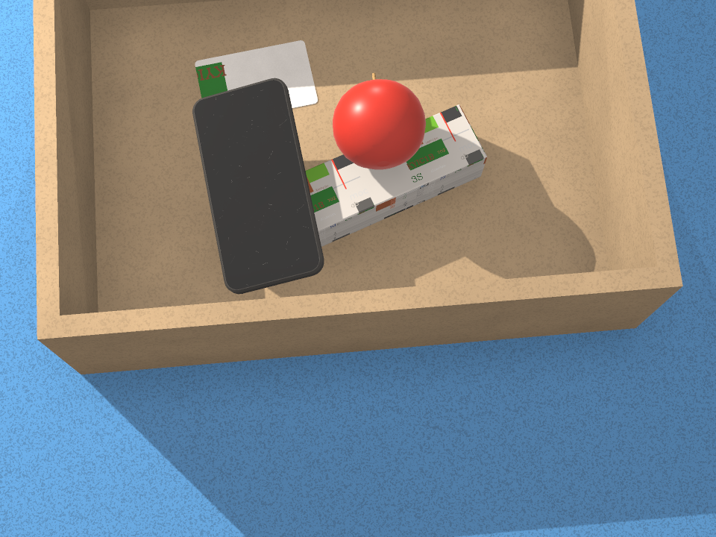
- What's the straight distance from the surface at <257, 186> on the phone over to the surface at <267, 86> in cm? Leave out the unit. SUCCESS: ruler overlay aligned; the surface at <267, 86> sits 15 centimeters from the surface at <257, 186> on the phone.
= 15
